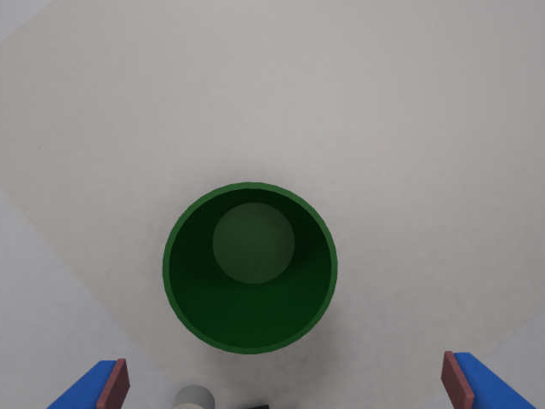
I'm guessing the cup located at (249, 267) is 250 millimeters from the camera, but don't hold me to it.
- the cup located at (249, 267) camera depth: 295 millimeters.
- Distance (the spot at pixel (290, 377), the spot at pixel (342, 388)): 36 millimeters.
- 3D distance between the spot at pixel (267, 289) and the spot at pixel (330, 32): 163 millimeters.
